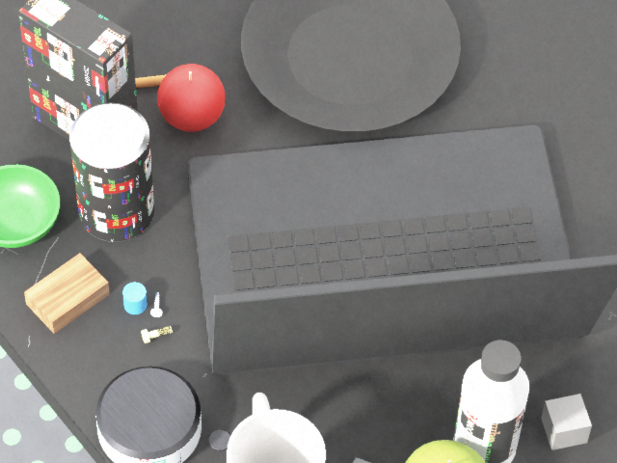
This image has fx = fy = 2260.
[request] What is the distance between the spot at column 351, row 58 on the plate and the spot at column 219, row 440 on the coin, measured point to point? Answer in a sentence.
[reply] I'd say 0.41 m.
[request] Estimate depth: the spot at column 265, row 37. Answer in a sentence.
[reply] It's about 2.06 m away.
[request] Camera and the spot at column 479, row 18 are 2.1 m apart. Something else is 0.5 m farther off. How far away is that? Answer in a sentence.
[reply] That comes to 2.6 m.
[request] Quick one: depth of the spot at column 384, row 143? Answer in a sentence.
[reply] It's 2.01 m away.
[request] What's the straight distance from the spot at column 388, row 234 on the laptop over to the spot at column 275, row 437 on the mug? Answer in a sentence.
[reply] I get 0.25 m.
